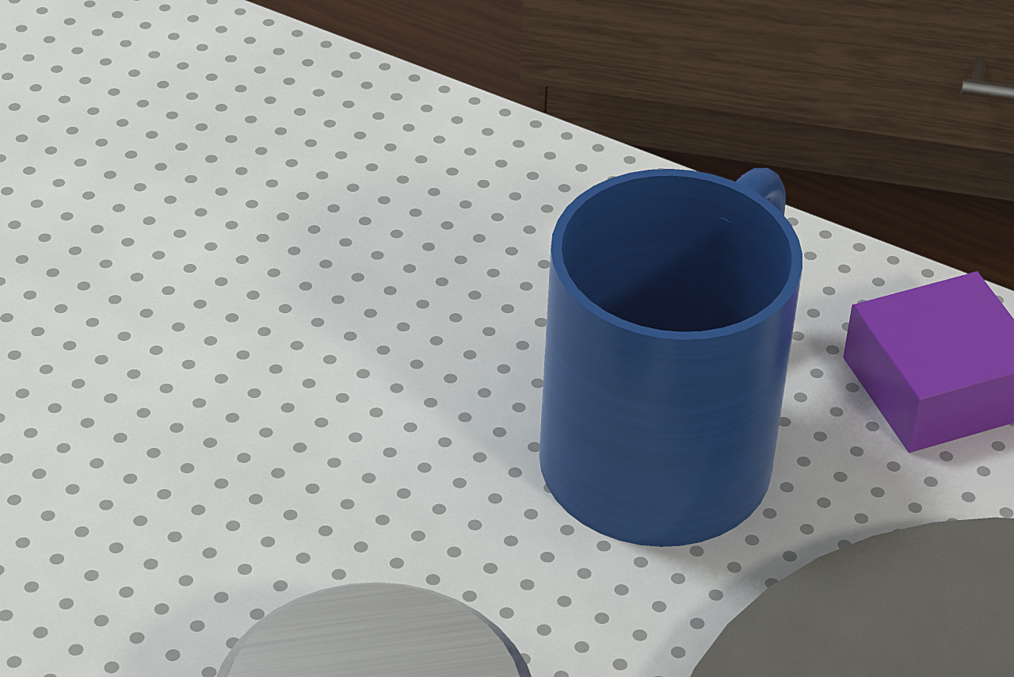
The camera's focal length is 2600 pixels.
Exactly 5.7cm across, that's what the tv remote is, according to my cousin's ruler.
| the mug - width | 6.8cm. |
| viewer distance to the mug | 70.9cm. |
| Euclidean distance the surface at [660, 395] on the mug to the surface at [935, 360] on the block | 11cm. |
